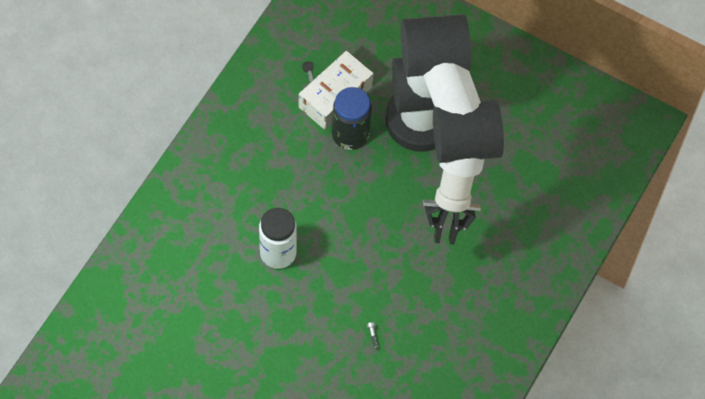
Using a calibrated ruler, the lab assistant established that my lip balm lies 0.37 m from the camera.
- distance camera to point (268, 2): 4.86 m
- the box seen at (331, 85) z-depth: 3.72 m
